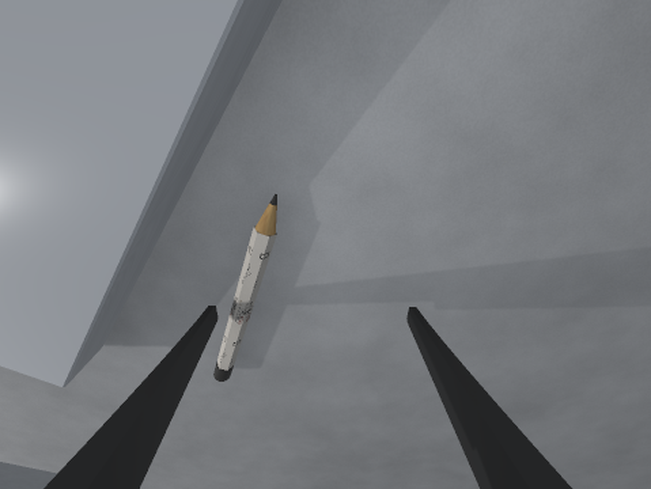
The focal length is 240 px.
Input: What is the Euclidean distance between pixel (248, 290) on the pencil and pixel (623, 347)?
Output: Pixel (248, 290) on the pencil and pixel (623, 347) are 21.7 cm apart.
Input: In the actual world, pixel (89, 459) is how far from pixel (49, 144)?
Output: Taking depth into account, pixel (89, 459) and pixel (49, 144) are 8.2 cm apart.
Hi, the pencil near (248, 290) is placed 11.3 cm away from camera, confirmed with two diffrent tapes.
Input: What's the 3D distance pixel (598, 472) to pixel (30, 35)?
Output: Straight-line distance, pixel (598, 472) to pixel (30, 35): 45.1 cm.
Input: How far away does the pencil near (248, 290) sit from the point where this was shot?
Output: In camera coordinates, the pencil near (248, 290) has a depth of 11.3 cm.
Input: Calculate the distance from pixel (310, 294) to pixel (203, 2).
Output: Measured point to point, pixel (310, 294) and pixel (203, 2) are 11.1 cm apart.
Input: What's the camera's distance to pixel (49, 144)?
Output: The camera sees pixel (49, 144) at a depth of 6.6 cm.
